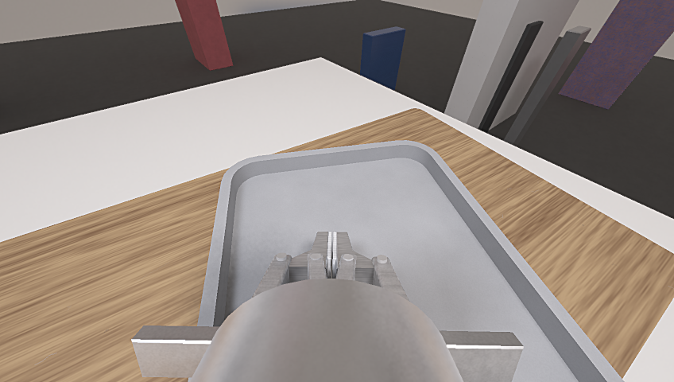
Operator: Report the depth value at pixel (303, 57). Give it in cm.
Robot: 248.2 cm
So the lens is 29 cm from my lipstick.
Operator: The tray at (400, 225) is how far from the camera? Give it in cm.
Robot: 18.9 cm
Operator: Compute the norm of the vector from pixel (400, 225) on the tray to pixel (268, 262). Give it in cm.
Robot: 9.9 cm
